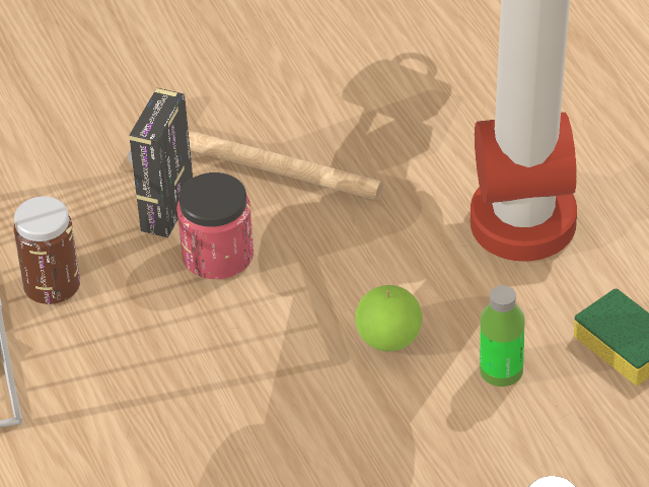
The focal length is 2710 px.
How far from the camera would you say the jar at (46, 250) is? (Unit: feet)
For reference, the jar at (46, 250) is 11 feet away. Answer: 11 feet
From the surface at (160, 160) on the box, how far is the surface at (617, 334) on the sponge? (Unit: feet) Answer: 2 feet
